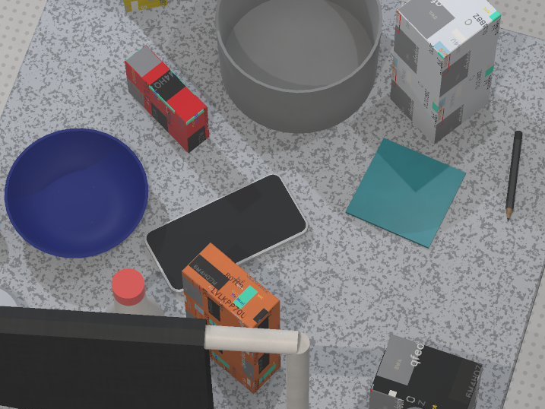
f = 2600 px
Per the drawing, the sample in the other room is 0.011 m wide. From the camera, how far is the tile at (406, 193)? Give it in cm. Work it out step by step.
Physical size ≈ 9.3 cm
Edge pixels: (364, 175), (447, 210)
Size in pixels = √((447 − 364)² + (210 − 175)²) = 90 px
Distance from the camera = focal length × physical size ÷ size in pixels = 2600 × 9.3 ÷ 90 = 268.7 cm
